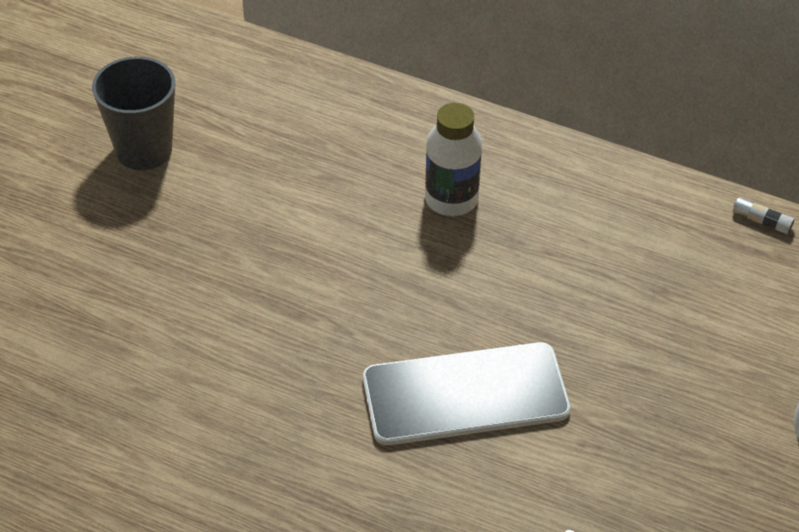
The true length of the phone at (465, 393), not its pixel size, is 0.15 meters.
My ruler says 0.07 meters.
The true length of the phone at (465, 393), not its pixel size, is 0.07 meters.
